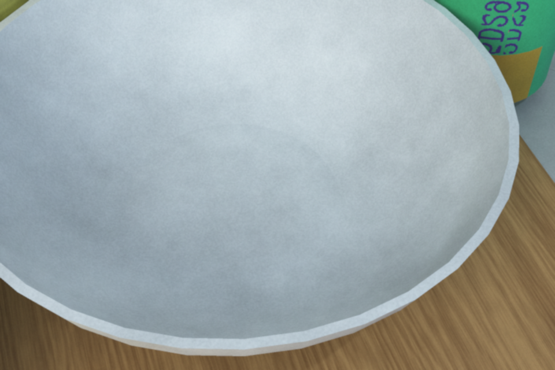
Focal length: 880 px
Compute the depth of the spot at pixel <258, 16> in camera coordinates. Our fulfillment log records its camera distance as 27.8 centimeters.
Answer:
27.8 centimeters.
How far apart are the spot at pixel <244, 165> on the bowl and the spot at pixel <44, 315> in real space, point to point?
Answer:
7.2 centimeters.
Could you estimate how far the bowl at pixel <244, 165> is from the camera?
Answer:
26 centimeters.
